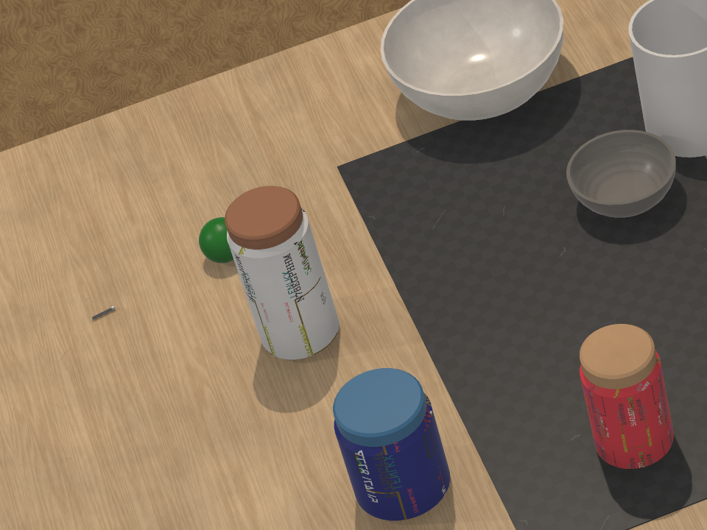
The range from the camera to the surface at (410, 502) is 6.4 feet.
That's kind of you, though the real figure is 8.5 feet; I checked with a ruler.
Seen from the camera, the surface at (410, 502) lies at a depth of 8.5 feet.
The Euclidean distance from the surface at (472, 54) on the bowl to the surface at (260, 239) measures 1.8 feet.
